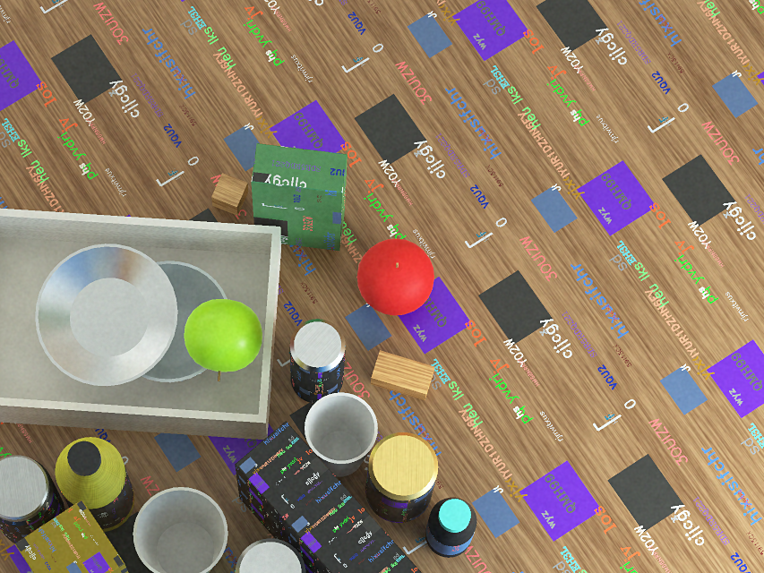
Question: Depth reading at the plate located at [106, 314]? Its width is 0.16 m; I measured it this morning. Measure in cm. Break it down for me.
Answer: Actual size ≈ 16.0 cm (your figure)
Edge pixels: (35, 314), (176, 314)
Size in the image = 176 − 35 = 141 px
Focal length ≈ 2360 px
Depth = focal length × actual size / size in the image = 2360 × 16.0 / 141 = 267.8 cm
